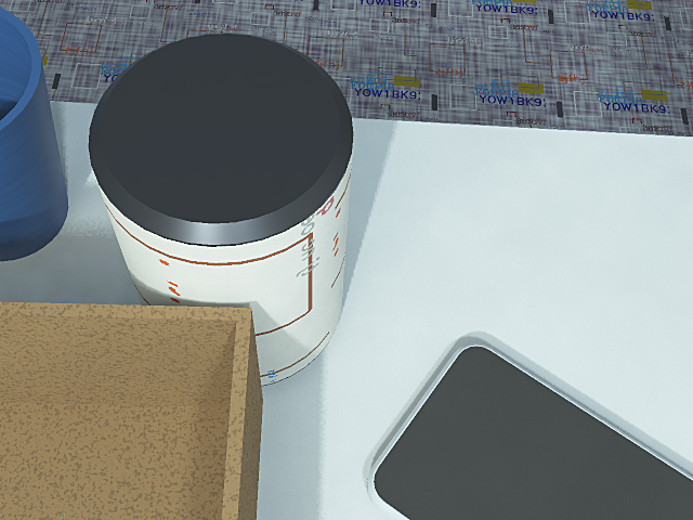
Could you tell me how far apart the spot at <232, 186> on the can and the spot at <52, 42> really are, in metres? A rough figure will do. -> 1.11 meters
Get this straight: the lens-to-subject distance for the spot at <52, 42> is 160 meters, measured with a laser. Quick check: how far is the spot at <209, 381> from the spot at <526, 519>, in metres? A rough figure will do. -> 0.12 meters
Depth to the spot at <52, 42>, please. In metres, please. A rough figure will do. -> Roughly 1.25 meters. The 160 meters figure must have the wrong number or unit.
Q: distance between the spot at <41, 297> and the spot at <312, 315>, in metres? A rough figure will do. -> 0.11 meters
